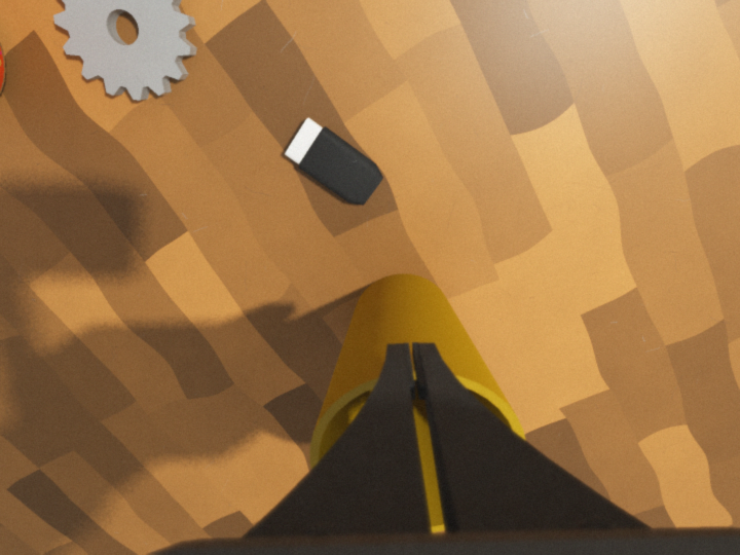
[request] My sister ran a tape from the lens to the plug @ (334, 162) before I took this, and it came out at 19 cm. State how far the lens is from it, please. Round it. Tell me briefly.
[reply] The camera is 19 cm from the plug @ (334, 162).
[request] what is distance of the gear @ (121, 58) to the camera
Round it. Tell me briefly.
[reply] That's 18 cm.
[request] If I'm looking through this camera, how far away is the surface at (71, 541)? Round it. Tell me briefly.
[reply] Depth: 30 cm.
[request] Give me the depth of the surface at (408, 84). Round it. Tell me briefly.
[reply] 18 cm from the camera.
